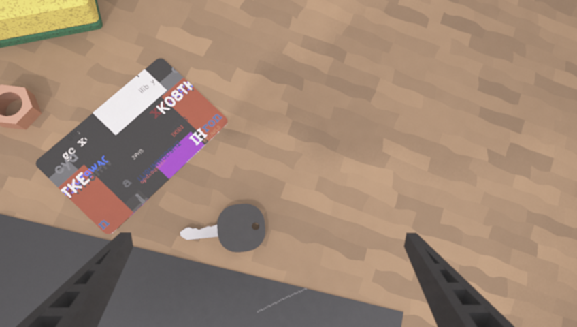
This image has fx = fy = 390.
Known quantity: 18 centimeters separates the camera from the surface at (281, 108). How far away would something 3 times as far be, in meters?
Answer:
0.54
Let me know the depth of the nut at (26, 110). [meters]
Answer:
0.156
